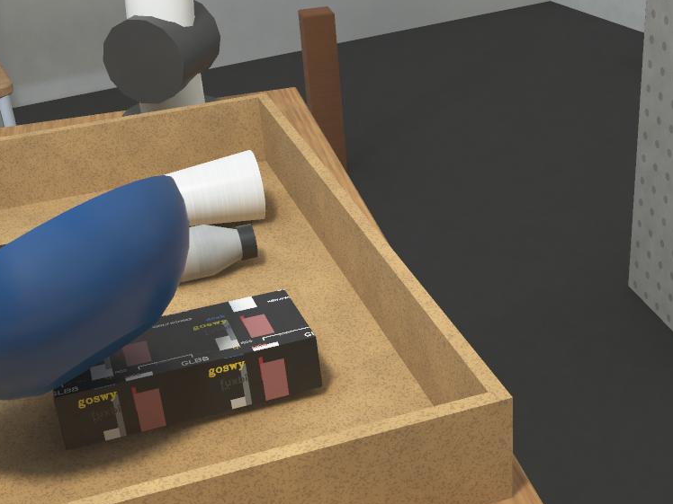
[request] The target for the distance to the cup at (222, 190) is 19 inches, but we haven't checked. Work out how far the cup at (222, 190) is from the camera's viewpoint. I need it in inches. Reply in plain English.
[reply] In camera coordinates, the cup at (222, 190) has a depth of 37.3 inches.
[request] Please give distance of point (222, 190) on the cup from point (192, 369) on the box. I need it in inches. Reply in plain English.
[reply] Measured point to point, point (222, 190) on the cup and point (192, 369) on the box are 11.5 inches apart.
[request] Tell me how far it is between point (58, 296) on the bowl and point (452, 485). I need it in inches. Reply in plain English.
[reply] Straight-line distance, point (58, 296) on the bowl to point (452, 485): 9.8 inches.
